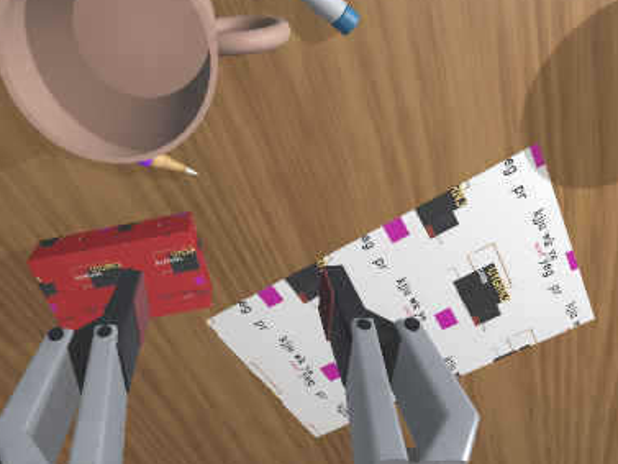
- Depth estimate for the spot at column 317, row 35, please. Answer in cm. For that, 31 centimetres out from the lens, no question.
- The depth at the spot at column 317, row 35 is 31 cm.
